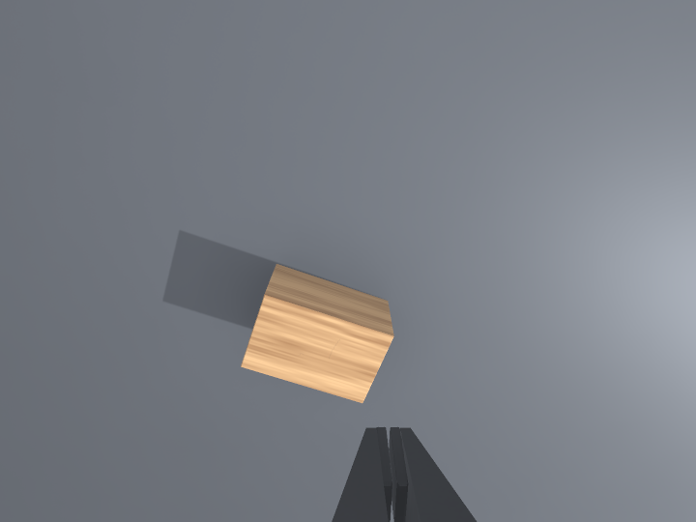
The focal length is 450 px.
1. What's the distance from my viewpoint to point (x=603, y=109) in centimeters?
About 19.3 cm from the camera.
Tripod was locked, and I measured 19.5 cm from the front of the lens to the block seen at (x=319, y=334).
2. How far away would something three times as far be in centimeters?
That would be 58.5 cm.
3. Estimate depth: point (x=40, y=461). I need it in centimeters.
The depth is 26.8 cm.
